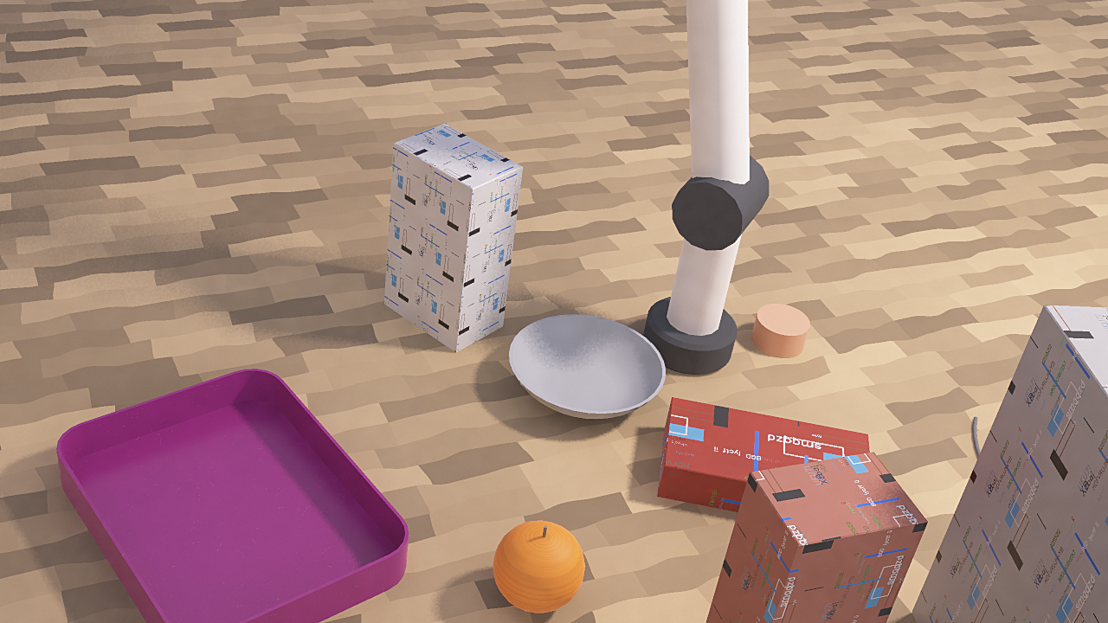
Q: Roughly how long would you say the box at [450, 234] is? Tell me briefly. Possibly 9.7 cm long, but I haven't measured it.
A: I make the box at [450, 234] about 18.9 cm.
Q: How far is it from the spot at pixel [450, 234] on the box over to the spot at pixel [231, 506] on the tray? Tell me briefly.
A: About 29.7 cm.
